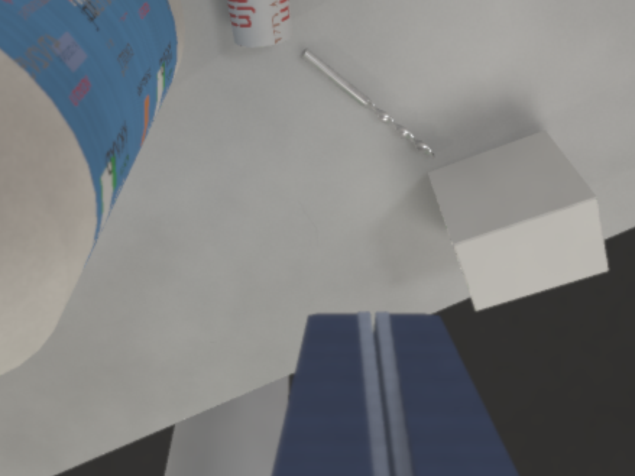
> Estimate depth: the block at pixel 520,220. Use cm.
About 18.3 cm
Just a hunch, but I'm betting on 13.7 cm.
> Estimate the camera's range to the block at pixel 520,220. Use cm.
About 18.3 cm
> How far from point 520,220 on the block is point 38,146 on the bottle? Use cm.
About 13.9 cm
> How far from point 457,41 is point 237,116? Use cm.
About 7.7 cm
